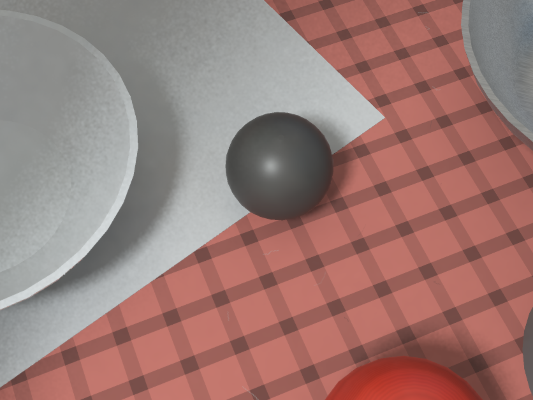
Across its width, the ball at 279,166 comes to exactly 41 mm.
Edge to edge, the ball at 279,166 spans 41 mm.
